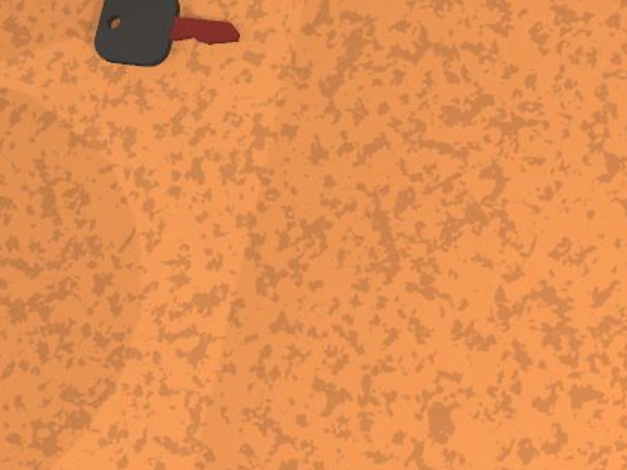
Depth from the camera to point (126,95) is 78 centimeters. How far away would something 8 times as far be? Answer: 624 centimeters
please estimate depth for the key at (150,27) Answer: 78 centimeters
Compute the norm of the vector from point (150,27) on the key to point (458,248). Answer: 11.7 centimeters
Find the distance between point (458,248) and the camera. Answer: 73.4 centimeters
